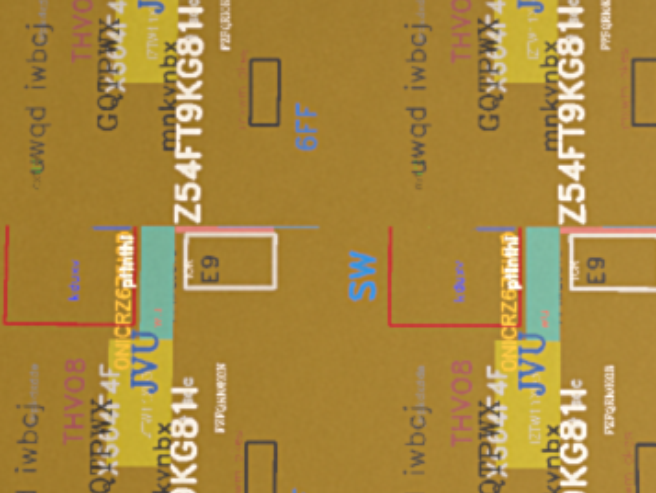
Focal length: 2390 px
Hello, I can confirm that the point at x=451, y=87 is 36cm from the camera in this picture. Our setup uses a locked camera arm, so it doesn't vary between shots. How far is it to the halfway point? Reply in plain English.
It works out to 18cm.
